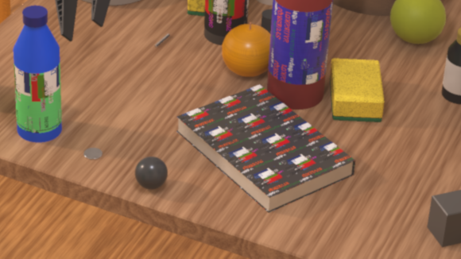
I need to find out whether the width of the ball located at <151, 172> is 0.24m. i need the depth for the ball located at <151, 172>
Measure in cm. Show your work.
Real span ≈ 3.8 cm
Endpoints: (135, 173), (167, 173)
Span in the image = 167 − 135 = 32 px
Focal length ≈ 1430 px
Depth = focal length × real span ÷ span in the image = 1430 × 3.8 ÷ 32 = 169.8 cm
